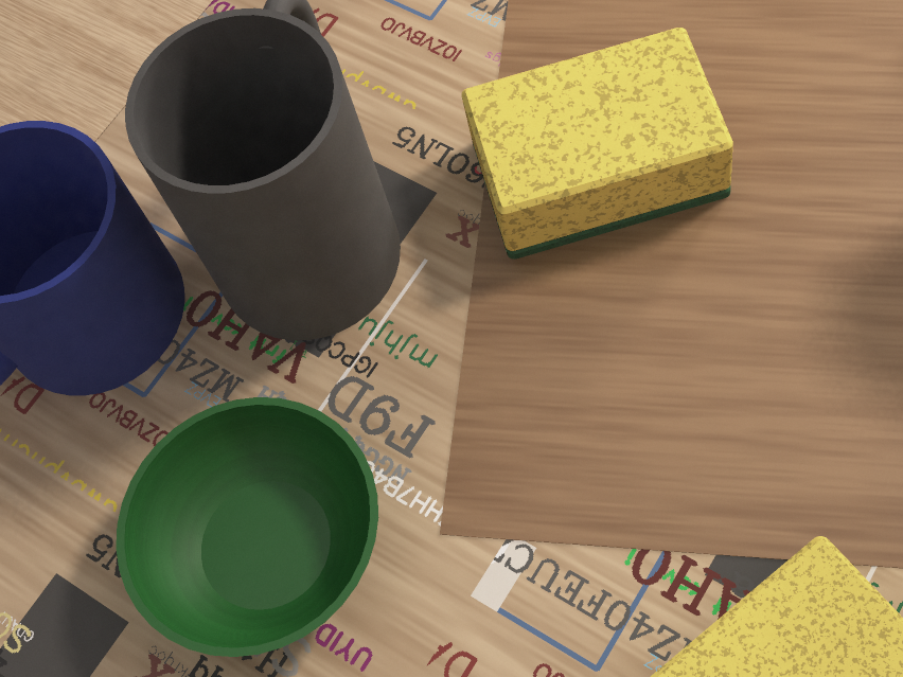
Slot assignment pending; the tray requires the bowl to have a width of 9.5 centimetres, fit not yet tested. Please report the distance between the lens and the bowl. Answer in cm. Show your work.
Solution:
Actual size ≈ 9.3 cm
Edges: (149, 624), (343, 430)
Size in the image = √((343 − 149)² + (624 − 430)²) = 274 px
Focal length ≈ 1470 px
Distance = focal length × actual size / size in the image = 1470 × 9.3 / 274 = 49.9 cm
